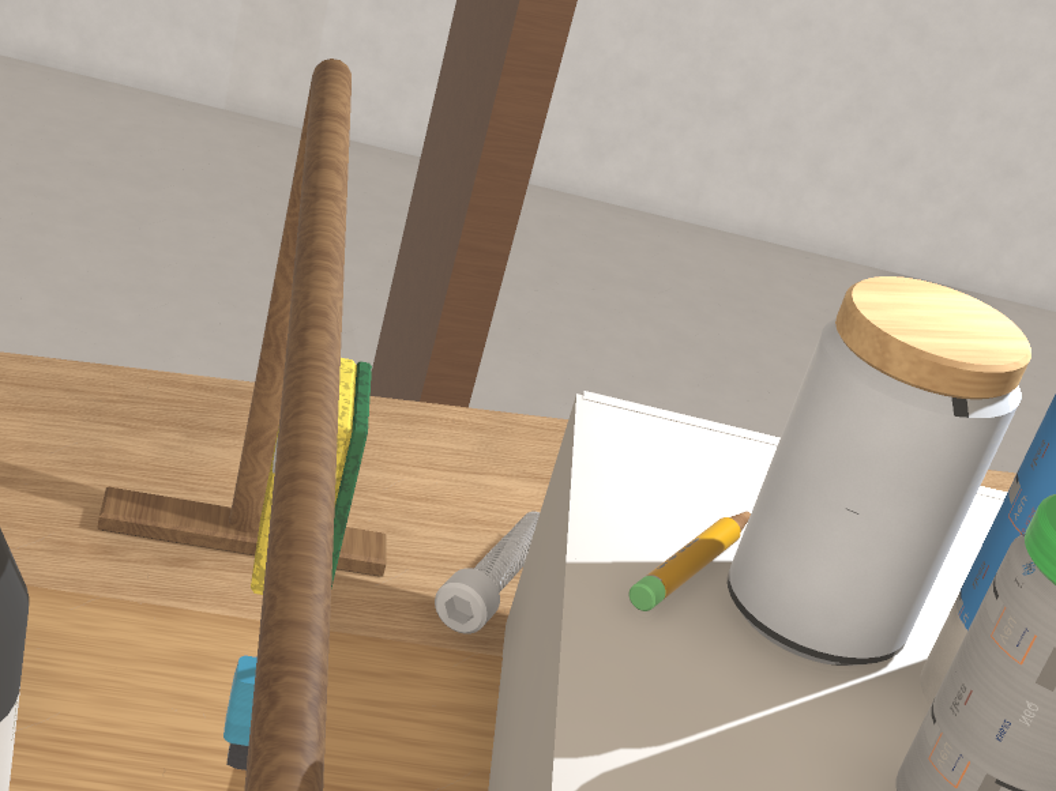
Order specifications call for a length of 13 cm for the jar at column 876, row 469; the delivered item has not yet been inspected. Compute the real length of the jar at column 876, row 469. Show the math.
Depth ~ 70.2 cm
Edges: (786, 650), (956, 292)
Size in the image = sqrt((956 - 786)**2 + (650 - 292)**2) = 396 px
Focal length ~ 1740 px
True size = depth * size in the image / focal length = 70.2 * 396 / 1740 = 16.0 cm
